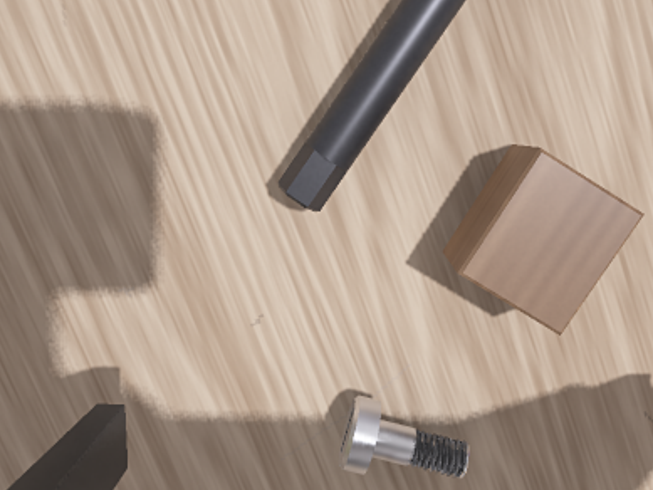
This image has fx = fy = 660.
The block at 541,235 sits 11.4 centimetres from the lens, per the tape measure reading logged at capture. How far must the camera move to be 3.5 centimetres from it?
7.9 centimetres
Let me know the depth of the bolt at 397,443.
13.3 centimetres
